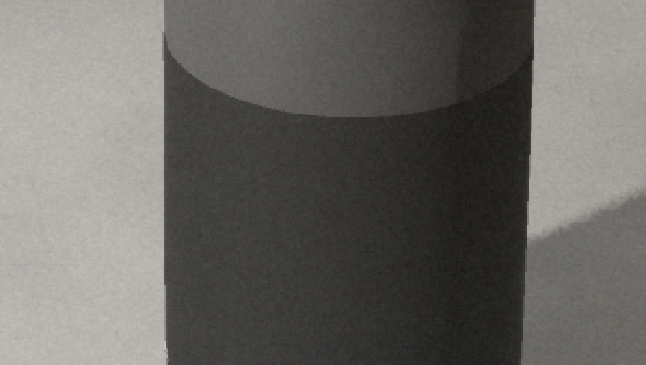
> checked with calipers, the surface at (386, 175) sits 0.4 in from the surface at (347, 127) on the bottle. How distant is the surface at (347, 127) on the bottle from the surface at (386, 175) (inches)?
0.4
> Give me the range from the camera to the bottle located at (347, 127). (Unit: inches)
26.1
